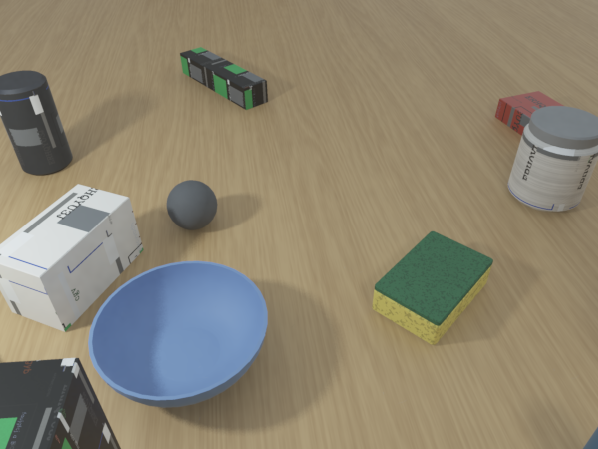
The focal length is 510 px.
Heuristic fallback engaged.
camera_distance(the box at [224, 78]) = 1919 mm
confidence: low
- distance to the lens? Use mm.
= 835
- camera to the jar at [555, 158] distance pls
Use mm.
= 566
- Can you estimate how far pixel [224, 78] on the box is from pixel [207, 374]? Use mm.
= 541
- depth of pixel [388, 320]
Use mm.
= 489
